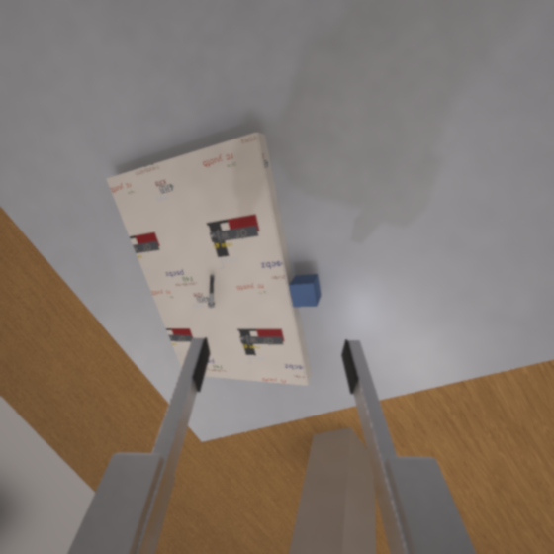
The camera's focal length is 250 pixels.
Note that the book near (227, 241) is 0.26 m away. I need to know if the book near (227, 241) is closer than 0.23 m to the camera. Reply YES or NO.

NO

